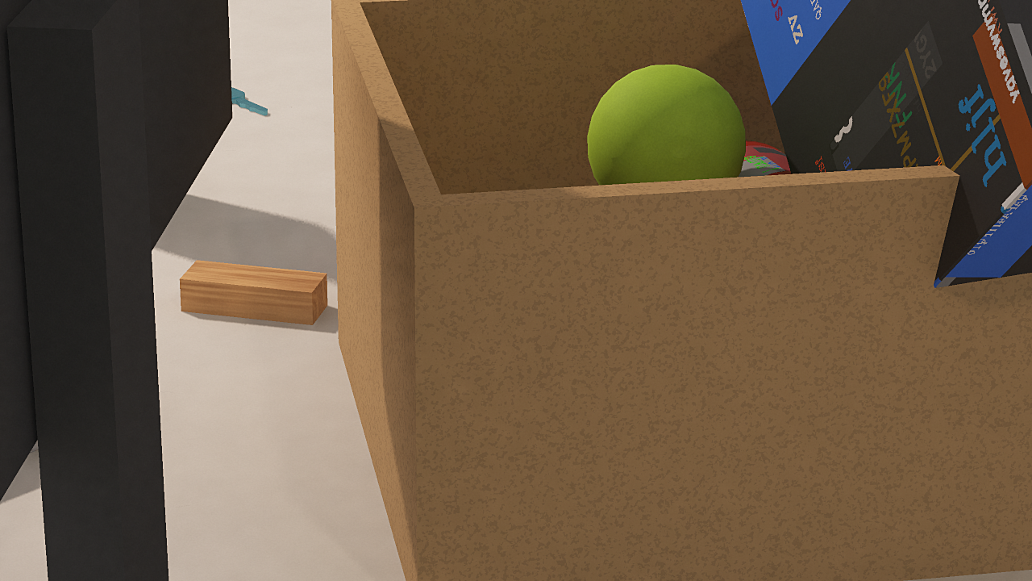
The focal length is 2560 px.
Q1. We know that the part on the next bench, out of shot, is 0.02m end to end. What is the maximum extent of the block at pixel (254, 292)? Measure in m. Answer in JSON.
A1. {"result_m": 0.07}

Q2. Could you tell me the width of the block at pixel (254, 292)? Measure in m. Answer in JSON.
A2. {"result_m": 0.03}

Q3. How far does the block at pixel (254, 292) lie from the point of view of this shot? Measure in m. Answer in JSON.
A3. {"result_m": 1.23}

